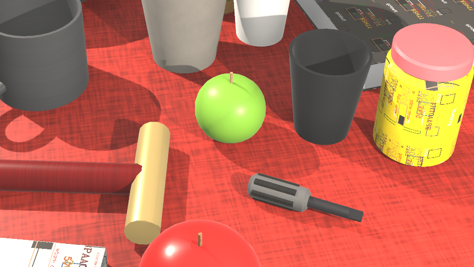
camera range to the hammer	61.7 centimeters
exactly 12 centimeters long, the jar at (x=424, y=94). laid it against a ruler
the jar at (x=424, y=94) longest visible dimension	12 centimeters
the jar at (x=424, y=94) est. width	6.8 centimeters
